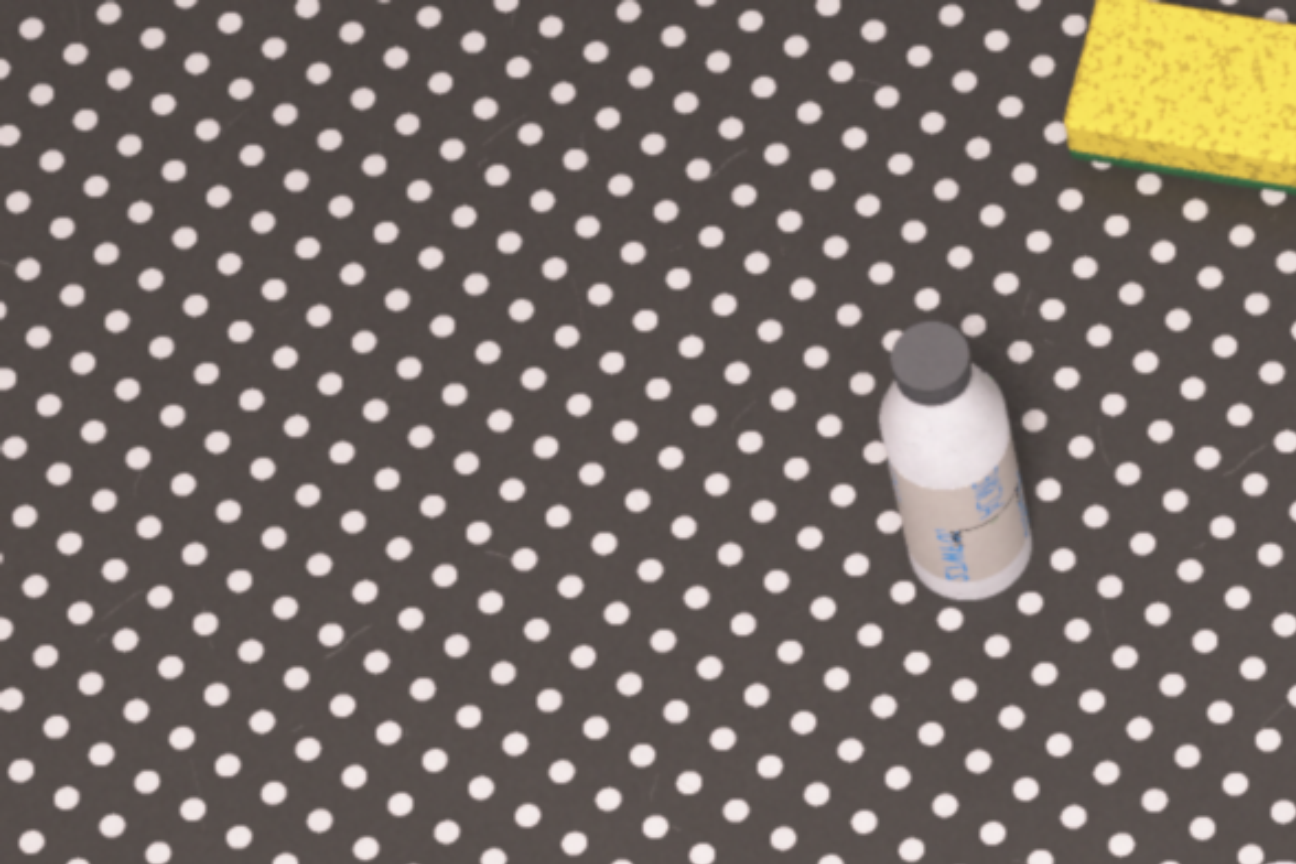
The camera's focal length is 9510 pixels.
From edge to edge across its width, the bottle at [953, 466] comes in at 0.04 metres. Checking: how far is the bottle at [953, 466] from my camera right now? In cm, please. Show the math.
Physical size = 4.0 cm (your figure)
Opposite edges: (892, 472), (1013, 448)
Size in pixels = sqrt((1013 - 892)**2 + (472 - 448)**2) = 123 px
Distance from the camera = focal length * physical size / size in pixels = 9510 * 4.0 / 123 = 309.3 cm
